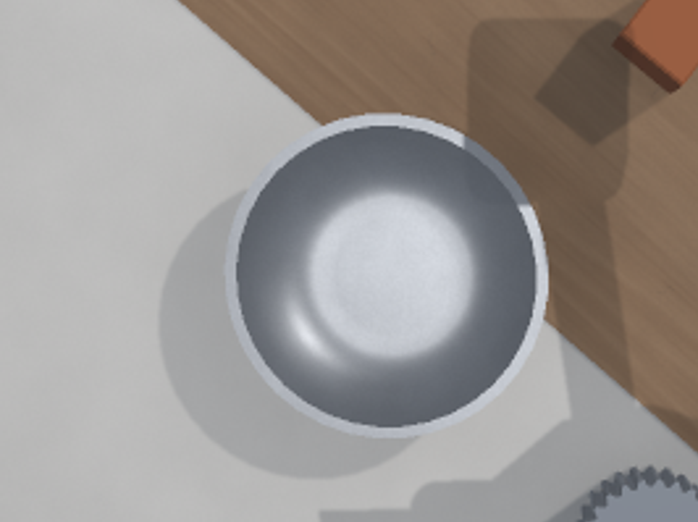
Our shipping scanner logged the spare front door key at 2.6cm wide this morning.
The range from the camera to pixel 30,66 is 31.5cm.
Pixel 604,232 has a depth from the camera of 29.6cm.
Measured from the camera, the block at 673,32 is 27.2cm away.
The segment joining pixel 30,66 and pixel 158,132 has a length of 3.8cm.
